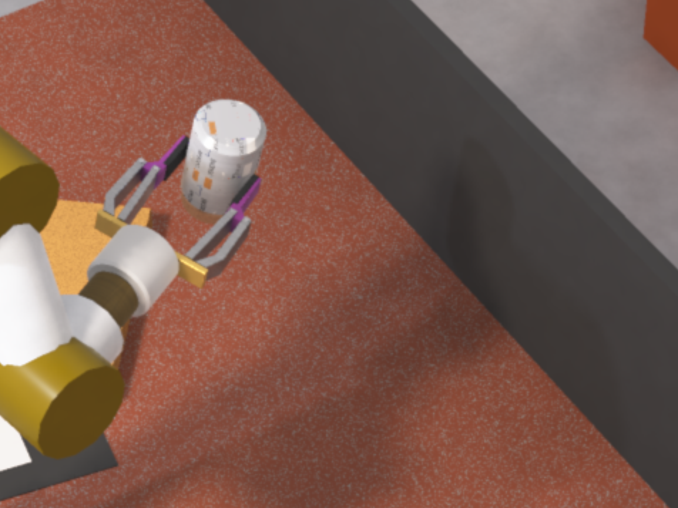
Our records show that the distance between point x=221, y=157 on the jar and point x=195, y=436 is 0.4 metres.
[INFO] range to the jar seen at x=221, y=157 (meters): 2.9
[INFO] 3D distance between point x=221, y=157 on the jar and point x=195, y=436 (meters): 0.4
